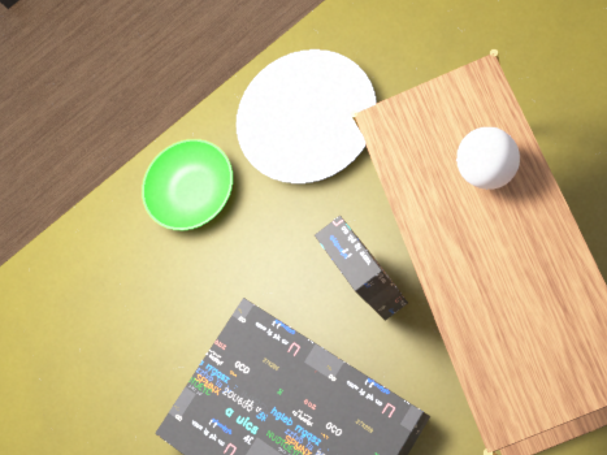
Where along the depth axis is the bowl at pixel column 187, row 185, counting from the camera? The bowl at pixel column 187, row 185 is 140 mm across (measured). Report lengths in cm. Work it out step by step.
Actual size = 14.0 cm (your figure)
Endpoints: (153, 218), (220, 151)
Size in the image = sqrt((220 - 153)^2 + (218 - 151)^2) = 95 px
Focal length: about 900 px
Depth = focal length * actual size / size in the image = 900 * 14.0 / 95 = 132.6 cm
